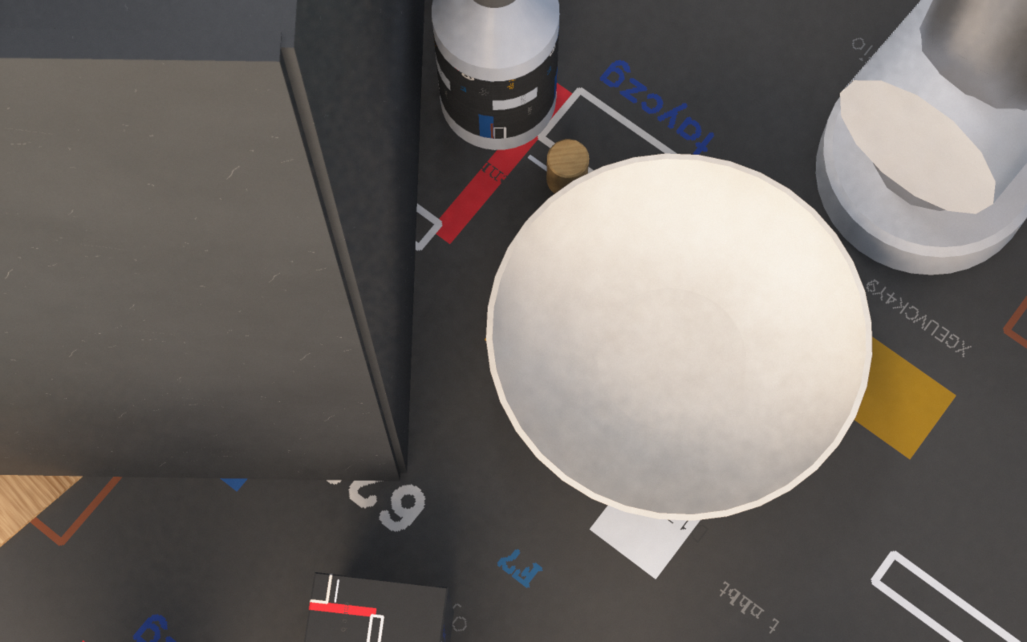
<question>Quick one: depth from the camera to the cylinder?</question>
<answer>950mm</answer>
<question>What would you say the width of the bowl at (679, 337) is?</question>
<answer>193mm</answer>
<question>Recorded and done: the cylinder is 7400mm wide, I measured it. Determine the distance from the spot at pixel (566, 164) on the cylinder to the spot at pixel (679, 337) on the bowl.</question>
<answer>110mm</answer>
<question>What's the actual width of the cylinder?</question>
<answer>7400mm can't be right. It looks like about 25mm.</answer>
